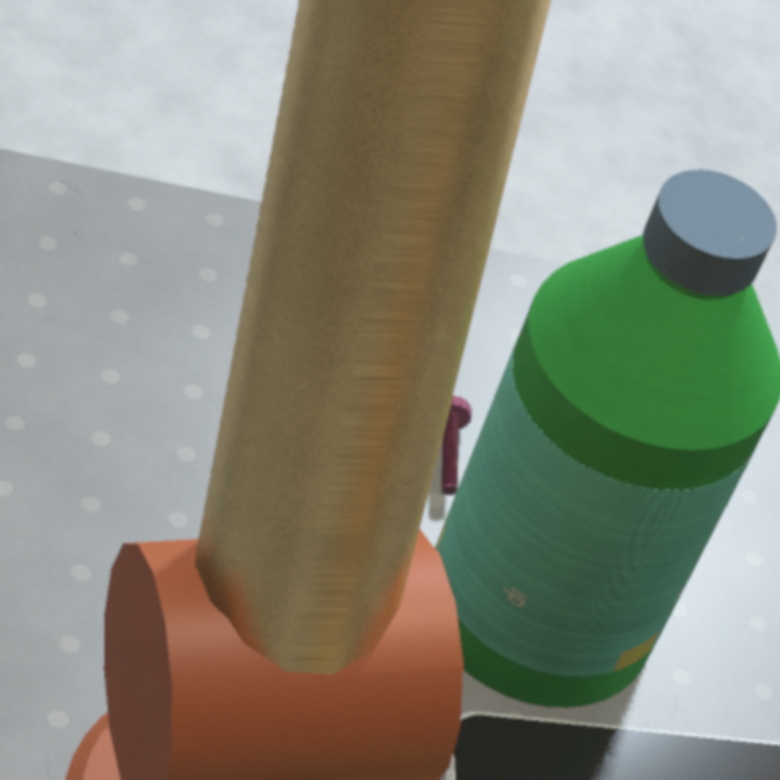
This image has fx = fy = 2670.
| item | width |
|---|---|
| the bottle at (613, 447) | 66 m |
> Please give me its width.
Roughly 66mm. The 66 m figure must have the wrong number or unit.
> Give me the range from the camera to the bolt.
Roughly 776mm from the viewpoint.
